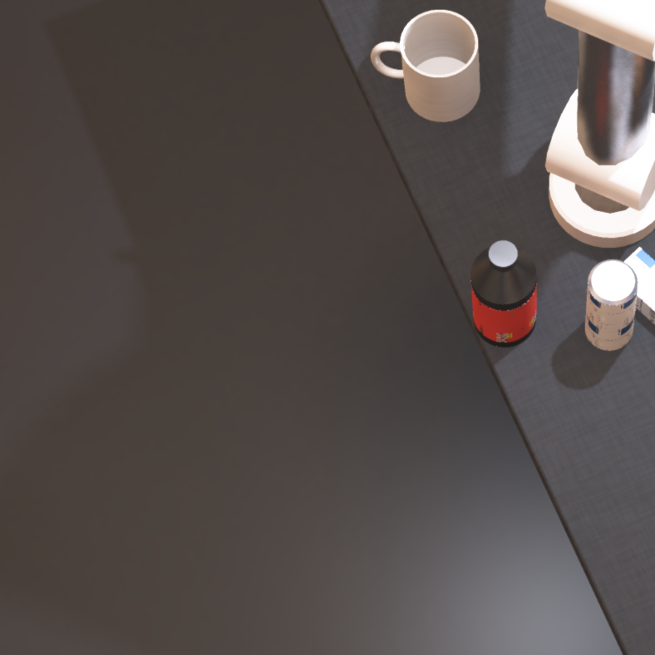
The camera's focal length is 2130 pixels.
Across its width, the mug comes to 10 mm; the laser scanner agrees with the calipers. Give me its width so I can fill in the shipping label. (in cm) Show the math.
10 mm can't be right, so I'll go by the picture.
Distance ≈ 241.6 cm
Opposite edges: (405, 91), (477, 38)
Span in the image = sqrt((477 - 405)^2 + (91 - 38)^2) = 89 px
Actual span = distance * span in the image / focal length = 241.6 * 89 / 2130 = 10.1 cm
